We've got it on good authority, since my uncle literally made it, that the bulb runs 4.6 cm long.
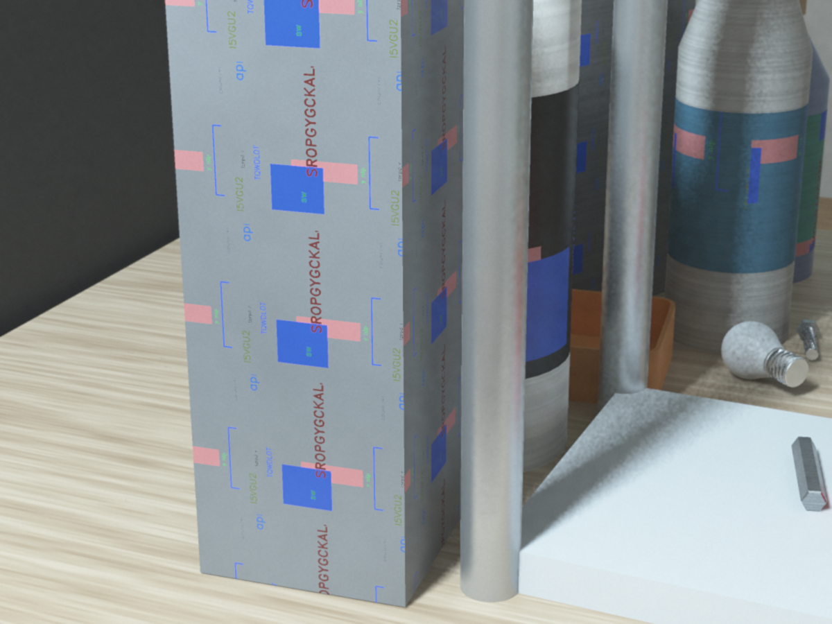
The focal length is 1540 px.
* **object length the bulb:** 4.6 cm
